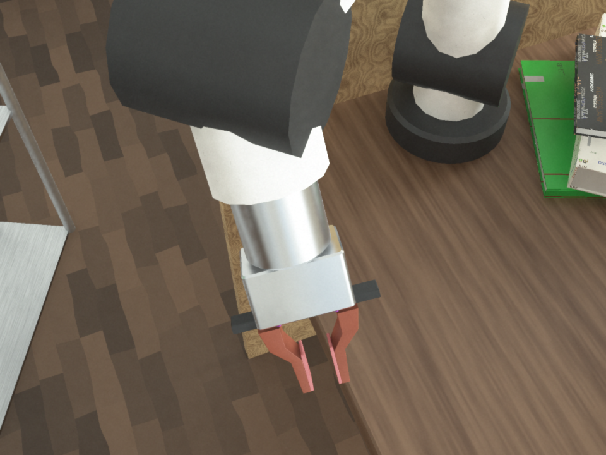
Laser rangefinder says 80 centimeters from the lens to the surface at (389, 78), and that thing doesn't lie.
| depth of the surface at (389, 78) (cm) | 80 |
